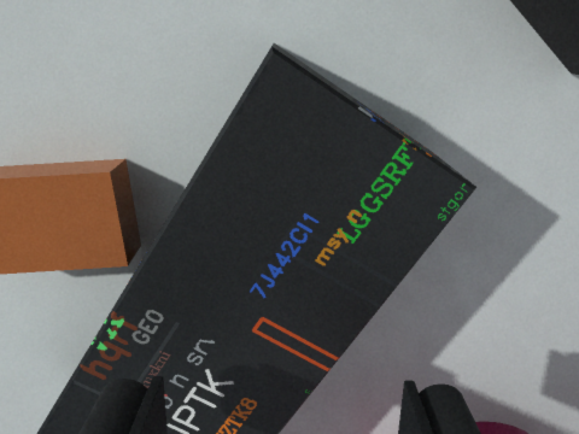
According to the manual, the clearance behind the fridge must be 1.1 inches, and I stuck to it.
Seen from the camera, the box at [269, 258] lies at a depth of 4.2 inches.
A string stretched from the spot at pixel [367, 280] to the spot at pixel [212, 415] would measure 2 inches.
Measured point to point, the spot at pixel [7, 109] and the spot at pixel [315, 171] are 3.3 inches apart.
